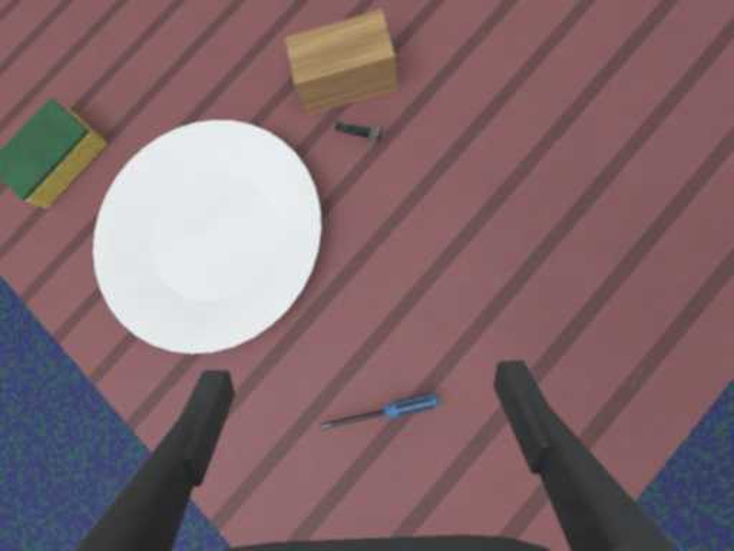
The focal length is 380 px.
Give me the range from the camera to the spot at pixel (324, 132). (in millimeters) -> approximately 371mm
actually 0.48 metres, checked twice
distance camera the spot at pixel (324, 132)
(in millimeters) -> 480mm
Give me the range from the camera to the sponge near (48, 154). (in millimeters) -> approximately 481mm
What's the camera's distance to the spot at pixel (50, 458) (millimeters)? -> approximately 1321mm
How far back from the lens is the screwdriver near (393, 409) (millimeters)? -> approximately 397mm
